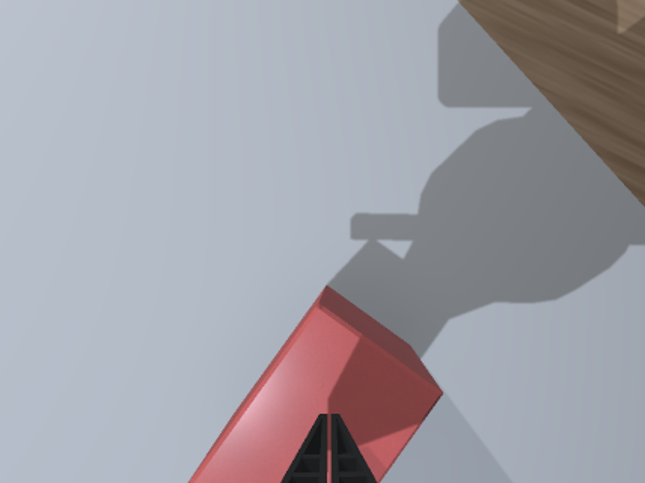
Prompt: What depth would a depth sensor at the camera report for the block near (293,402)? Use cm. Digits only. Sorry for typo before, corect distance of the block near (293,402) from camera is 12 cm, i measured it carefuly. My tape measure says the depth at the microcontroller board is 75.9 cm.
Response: 12

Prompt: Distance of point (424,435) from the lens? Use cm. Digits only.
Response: 17.9

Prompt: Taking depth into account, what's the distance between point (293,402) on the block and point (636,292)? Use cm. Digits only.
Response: 17.3

